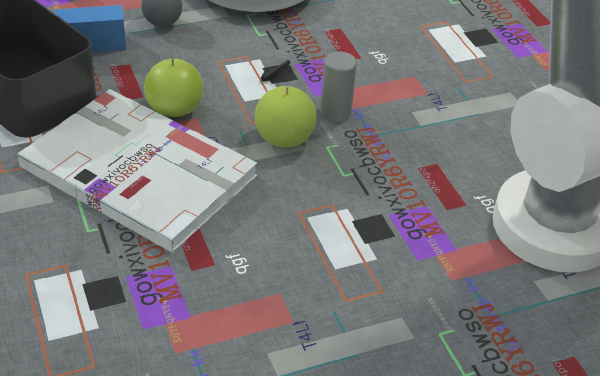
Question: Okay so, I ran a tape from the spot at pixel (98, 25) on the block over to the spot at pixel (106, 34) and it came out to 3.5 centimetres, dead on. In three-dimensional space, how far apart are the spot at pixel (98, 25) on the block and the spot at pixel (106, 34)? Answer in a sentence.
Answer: It comes to 3.5 centimetres.

